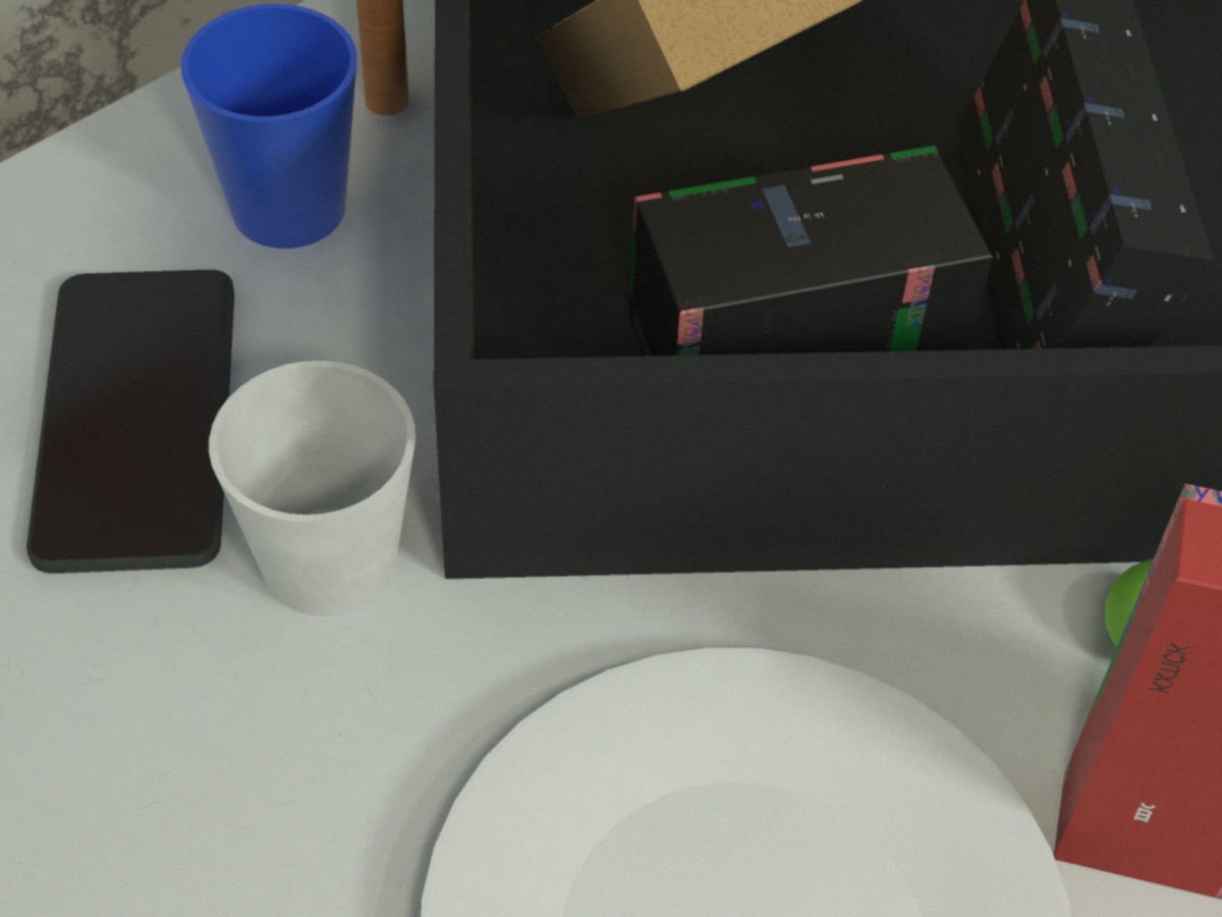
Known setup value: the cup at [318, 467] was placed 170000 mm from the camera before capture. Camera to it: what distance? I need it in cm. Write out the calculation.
170000 mm can't be right, so I'll go by the picture.
Physical size ≈ 7.1 cm
Edge pixels: (240, 524), (414, 443)
Size in the image = √((414 - 240)² + (524 - 443)²) = 192 px
Focal length ≈ 2050 px
Distance = focal length · physical size / size in the image = 2050 · 7.1 / 192 = 75.8 cm
